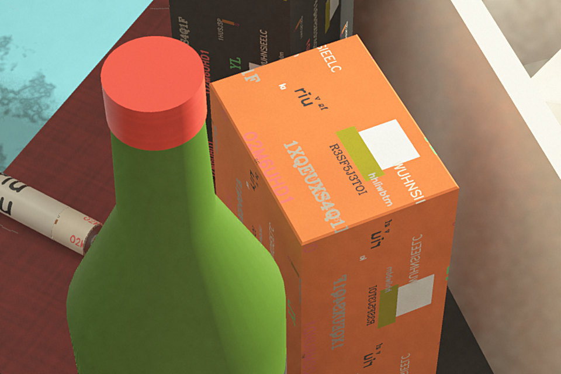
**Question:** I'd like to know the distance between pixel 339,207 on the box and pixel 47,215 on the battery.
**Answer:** 23.4 cm

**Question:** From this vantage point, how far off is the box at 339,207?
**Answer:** 60.4 cm

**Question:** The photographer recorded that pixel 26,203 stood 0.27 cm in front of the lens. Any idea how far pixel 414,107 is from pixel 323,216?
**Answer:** 16.6 cm

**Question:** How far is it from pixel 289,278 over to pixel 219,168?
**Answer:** 7.4 cm

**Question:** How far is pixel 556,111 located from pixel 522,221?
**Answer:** 9.9 cm

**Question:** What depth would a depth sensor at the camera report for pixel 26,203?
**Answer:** 0.27 cm can't be right. It looks like about 79.7 cm.

